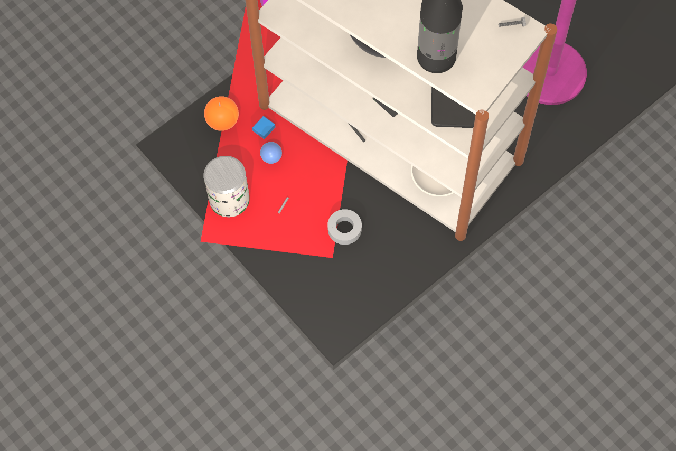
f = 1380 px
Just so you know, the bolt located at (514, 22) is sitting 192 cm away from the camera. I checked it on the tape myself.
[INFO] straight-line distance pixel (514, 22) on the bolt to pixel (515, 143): 43 cm
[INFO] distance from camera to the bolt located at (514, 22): 192 cm
